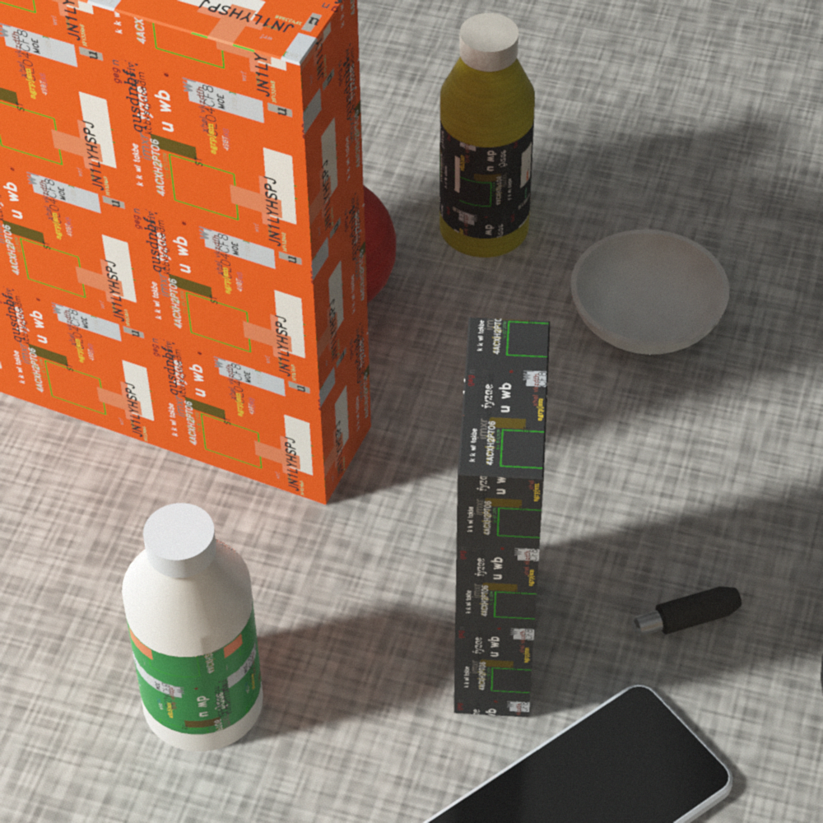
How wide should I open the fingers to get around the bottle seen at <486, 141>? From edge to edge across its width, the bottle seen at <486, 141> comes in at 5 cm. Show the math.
Real span ~ 5.0 cm (as stated)
No estimate is needed, so the answer is 5.0 cm.
